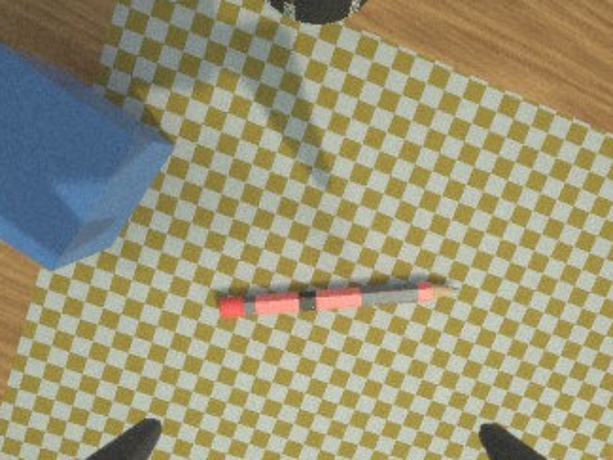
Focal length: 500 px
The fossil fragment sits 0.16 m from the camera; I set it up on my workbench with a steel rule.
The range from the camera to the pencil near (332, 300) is 0.21 m.
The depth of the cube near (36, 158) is 0.16 m.
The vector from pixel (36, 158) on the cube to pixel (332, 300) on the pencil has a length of 0.12 m.
